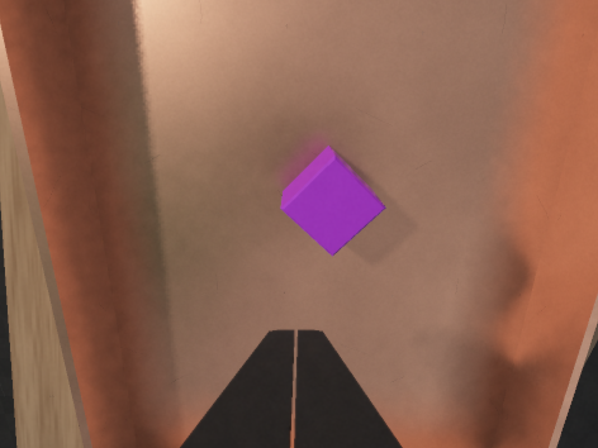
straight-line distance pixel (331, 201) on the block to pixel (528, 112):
0.085 meters
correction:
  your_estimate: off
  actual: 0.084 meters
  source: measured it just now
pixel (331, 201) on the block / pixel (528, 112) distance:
0.084 meters
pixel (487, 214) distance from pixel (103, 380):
0.171 meters
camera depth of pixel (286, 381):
0.071 meters
